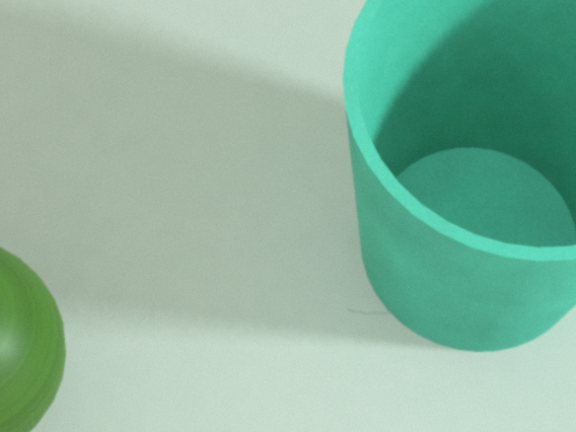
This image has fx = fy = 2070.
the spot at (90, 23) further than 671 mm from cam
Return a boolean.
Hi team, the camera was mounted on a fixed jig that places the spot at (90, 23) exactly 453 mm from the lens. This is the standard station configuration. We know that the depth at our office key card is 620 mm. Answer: false
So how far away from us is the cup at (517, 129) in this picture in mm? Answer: approximately 435 mm
